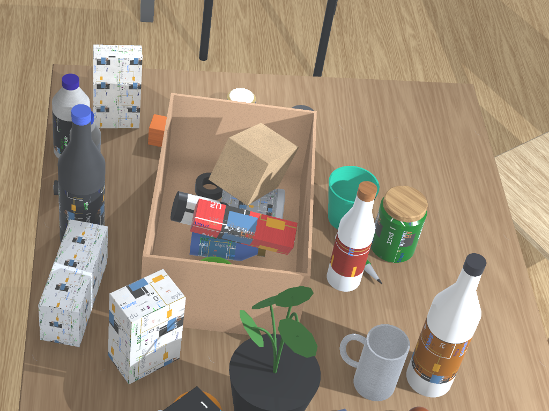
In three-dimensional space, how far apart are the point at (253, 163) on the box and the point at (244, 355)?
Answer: ~0.34 m
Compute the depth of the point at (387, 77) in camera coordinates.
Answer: Its depth is about 3.67 m.
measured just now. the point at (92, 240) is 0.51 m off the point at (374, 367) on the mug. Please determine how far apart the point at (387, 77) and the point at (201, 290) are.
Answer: I get 2.12 m.
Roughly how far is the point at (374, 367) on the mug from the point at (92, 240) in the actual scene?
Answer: It comes to 0.51 m.
